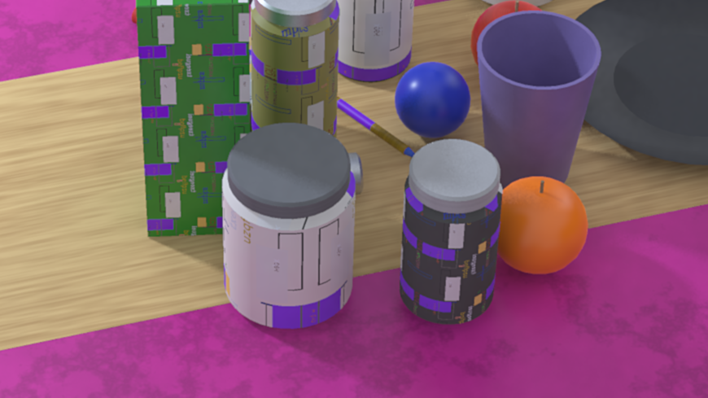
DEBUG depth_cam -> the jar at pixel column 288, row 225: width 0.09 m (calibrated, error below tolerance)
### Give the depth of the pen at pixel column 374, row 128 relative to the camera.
1.75 m

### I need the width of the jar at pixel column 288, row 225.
0.09 m

